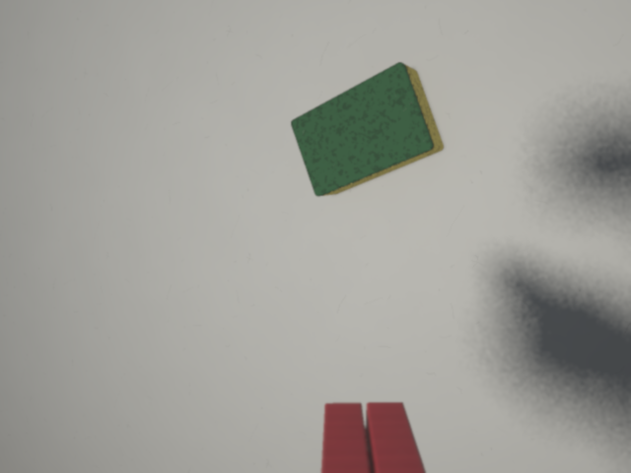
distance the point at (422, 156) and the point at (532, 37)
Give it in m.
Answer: About 0.103 m.
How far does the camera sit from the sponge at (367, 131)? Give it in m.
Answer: About 0.345 m.
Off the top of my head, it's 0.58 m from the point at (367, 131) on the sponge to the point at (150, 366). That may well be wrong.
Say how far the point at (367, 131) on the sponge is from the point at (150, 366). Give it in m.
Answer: About 0.381 m.
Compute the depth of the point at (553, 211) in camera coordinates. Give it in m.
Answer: About 0.322 m.
